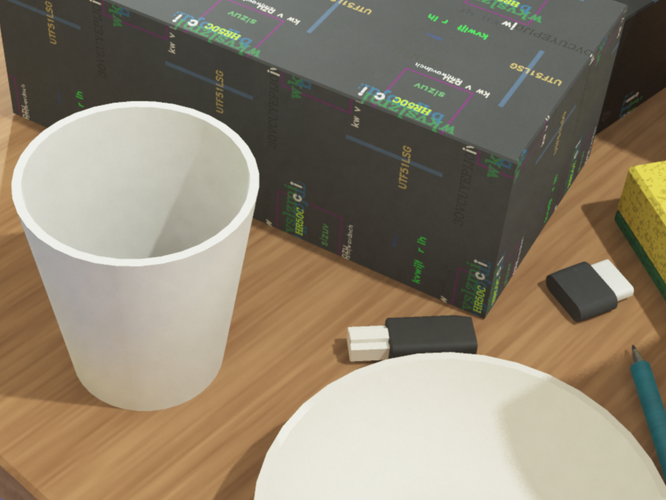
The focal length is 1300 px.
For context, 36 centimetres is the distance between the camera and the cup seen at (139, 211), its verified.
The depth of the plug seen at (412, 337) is 36 centimetres.
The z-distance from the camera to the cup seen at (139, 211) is 36 centimetres.
